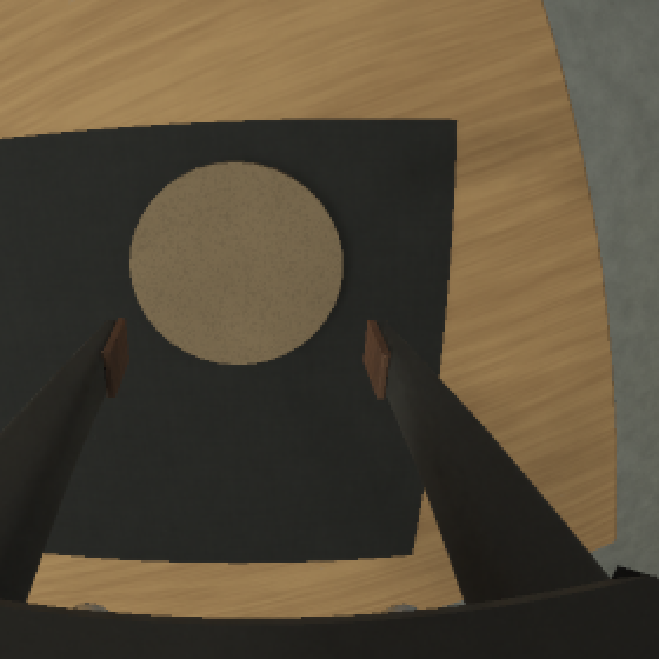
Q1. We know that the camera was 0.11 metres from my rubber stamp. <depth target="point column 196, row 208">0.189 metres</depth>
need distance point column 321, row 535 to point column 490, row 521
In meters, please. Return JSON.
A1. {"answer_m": 0.201}

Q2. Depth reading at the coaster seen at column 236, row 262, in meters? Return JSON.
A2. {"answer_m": 0.198}

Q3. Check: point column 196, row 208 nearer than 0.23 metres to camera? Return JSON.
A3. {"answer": true}

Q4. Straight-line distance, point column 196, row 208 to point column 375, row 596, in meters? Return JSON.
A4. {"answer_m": 0.209}

